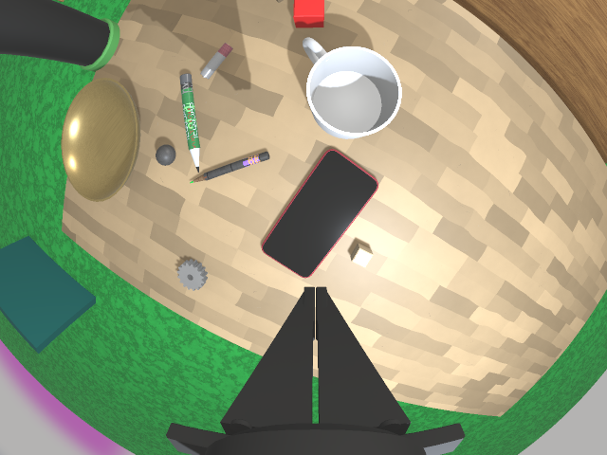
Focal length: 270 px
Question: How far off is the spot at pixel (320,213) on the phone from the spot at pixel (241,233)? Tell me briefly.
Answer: roughly 10.9 cm

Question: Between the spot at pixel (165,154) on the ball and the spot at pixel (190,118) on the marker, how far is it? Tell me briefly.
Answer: They're about 5.6 cm apart.

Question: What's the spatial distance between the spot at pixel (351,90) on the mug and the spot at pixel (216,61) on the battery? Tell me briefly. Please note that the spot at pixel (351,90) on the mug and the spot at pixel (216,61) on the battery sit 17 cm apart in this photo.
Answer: I'll go with the given 17 cm.

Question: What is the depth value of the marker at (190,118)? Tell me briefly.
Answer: That's 29.7 cm.

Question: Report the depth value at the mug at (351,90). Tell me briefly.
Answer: The depth is 28.5 cm.

